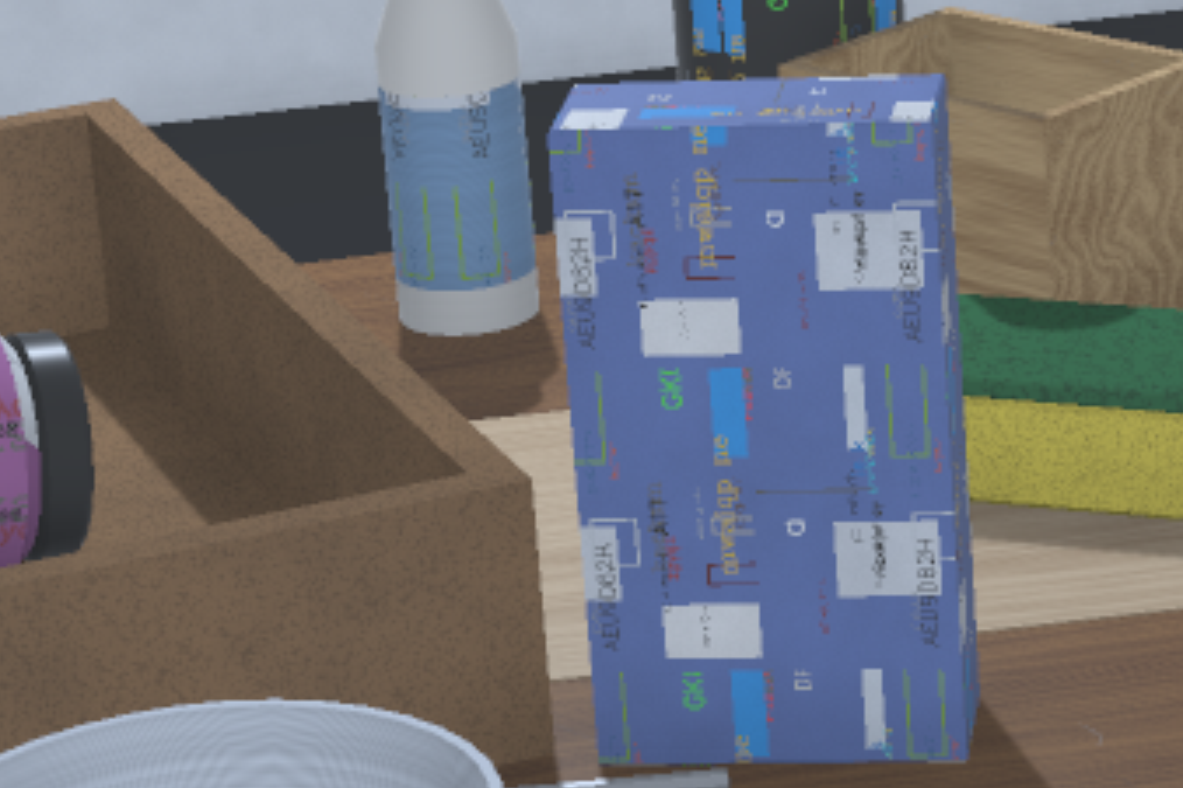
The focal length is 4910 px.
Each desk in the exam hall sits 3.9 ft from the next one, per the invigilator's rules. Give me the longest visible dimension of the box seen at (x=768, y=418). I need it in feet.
0.6 ft
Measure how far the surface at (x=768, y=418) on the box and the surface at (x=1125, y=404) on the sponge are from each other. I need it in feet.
0.6 ft
